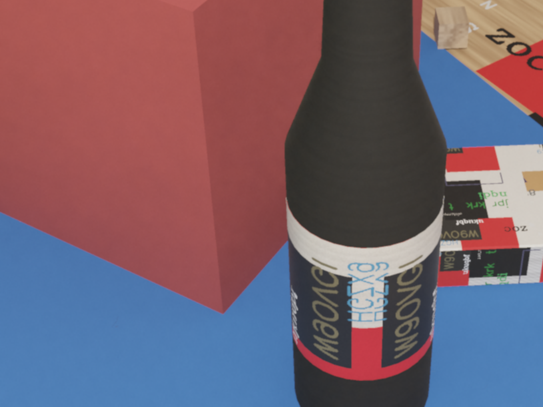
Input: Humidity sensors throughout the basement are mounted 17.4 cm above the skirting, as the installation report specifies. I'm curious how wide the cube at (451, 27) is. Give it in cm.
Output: 2.1 cm
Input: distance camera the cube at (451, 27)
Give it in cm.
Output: 70.4 cm
